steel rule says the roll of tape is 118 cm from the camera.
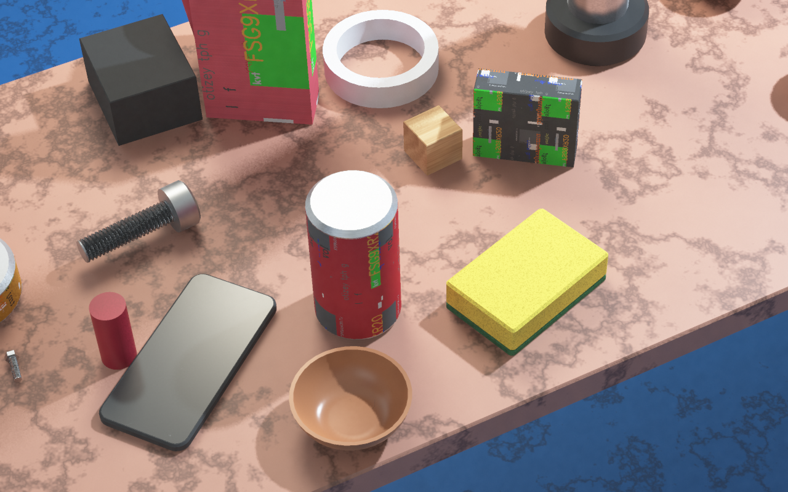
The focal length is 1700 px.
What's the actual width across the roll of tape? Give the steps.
Distance = 118.0 cm (your figure)
Endpoints: (323, 61), (437, 56)
Apparent span = sqrt((437 - 323)^2 + (61 - 56)^2) = 114 px
True span = distance * apparent span / focal length = 118.0 * 114 / 1700 = 7.9 cm
